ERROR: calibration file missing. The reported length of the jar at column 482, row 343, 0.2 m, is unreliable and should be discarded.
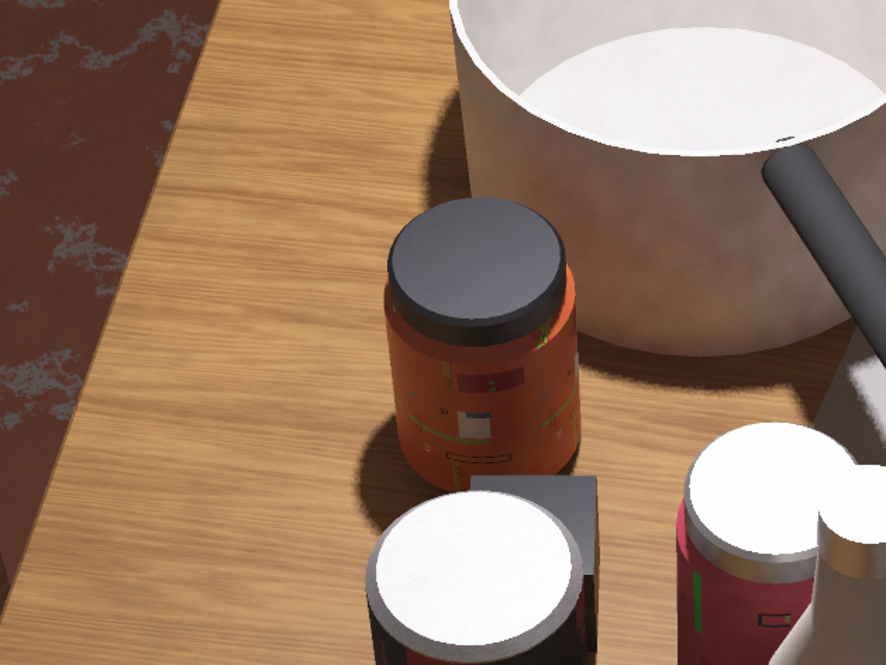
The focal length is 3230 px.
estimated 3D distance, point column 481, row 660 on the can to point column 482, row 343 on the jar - 0.157 m
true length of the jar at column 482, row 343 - 0.106 m
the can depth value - 1.072 m
